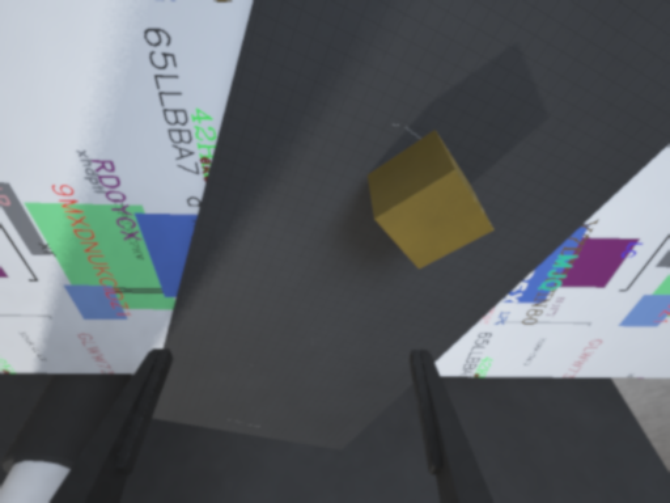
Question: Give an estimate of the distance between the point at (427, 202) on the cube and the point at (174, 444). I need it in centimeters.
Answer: 59.6

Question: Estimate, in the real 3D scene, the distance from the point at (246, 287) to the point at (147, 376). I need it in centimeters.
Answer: 17.8

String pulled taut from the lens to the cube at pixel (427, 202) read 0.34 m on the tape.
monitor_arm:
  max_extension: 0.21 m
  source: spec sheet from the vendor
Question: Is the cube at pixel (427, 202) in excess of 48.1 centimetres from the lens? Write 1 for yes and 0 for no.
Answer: 0

